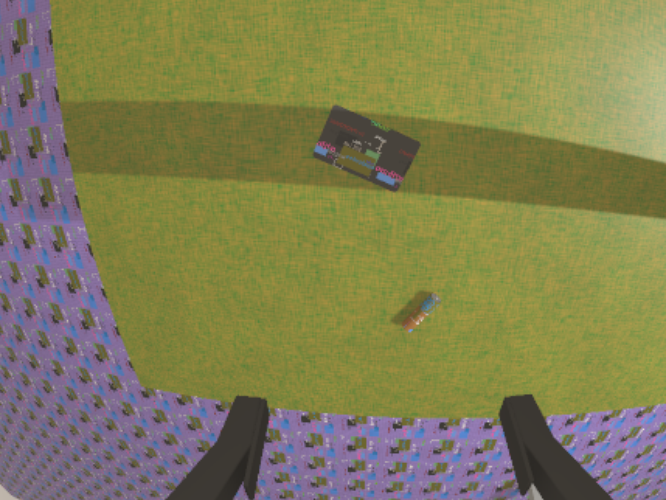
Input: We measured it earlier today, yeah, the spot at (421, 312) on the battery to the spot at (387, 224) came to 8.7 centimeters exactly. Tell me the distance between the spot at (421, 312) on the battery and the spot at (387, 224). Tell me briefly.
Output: From what you told me, 8.7 centimeters.
